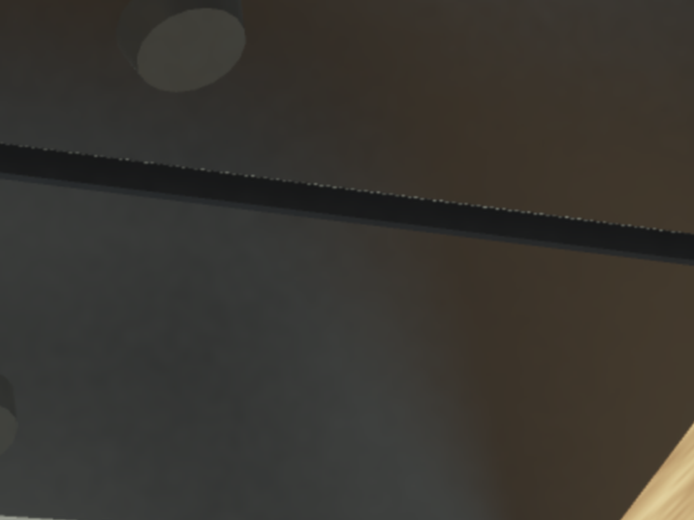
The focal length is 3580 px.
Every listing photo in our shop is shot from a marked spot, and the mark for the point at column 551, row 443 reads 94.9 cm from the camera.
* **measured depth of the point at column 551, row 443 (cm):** 94.9
